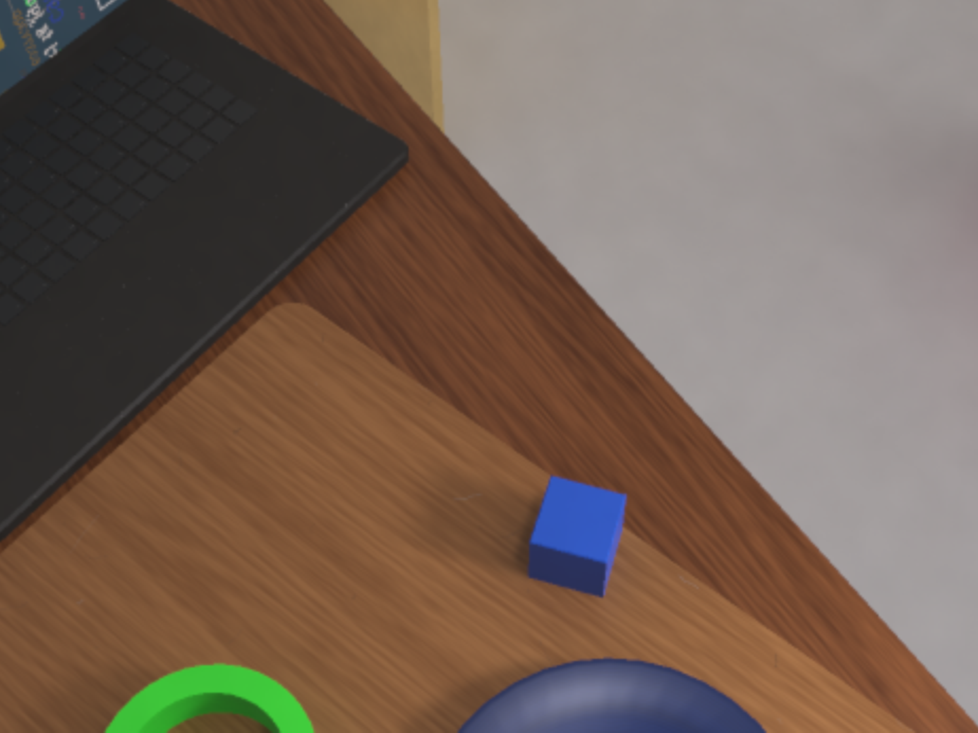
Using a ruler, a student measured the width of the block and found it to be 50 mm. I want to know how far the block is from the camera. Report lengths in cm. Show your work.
Actual span ≈ 5.0 cm, as given
Edges: (536, 525), (616, 547)
Span in the image = √((616 - 536)² + (547 - 525)²) = 83 px
Focal length ≈ 1610 px
Distance = focal length · actual span / span in the image = 1610 · 5.0 / 83 = 97.0 cm
